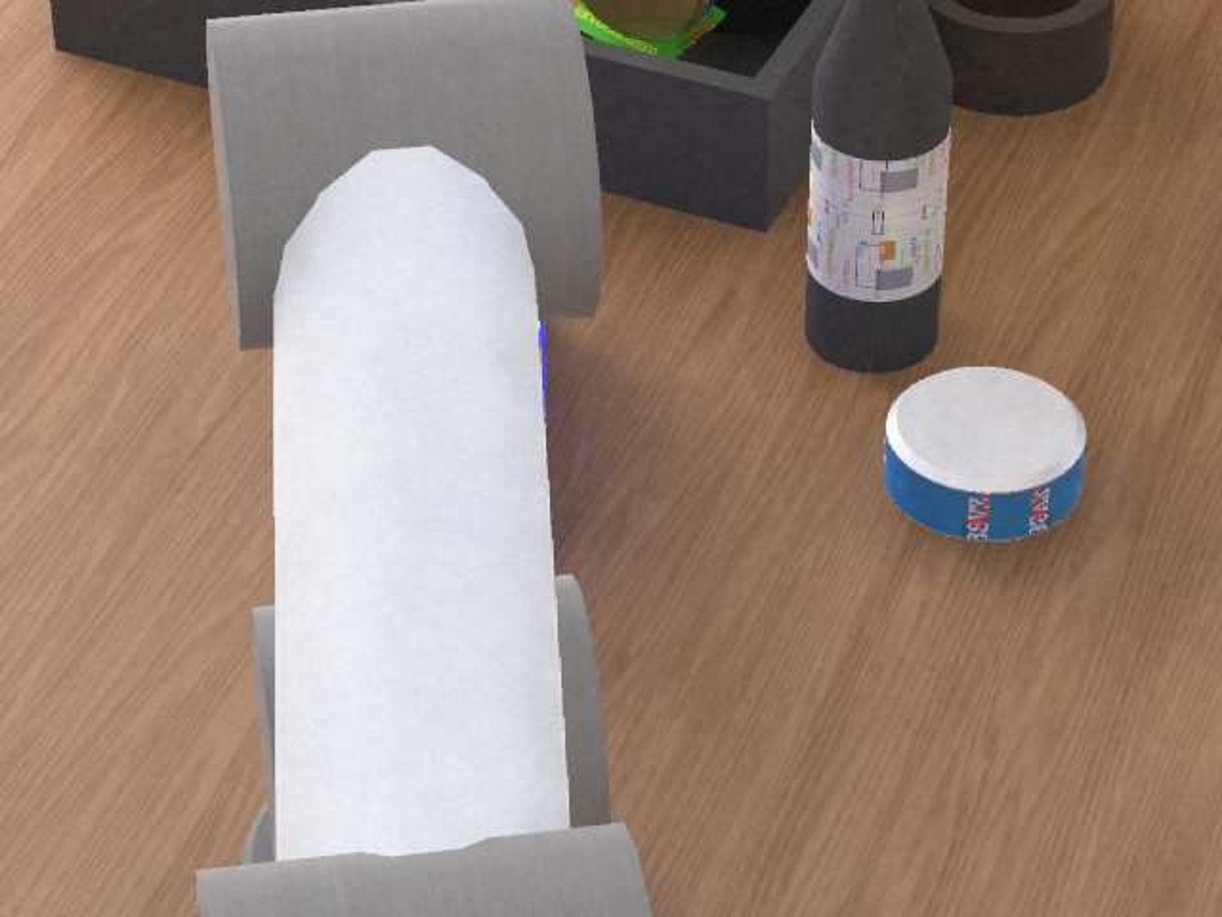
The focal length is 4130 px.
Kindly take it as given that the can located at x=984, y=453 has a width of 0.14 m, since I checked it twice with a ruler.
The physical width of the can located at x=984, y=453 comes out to 0.14 m.
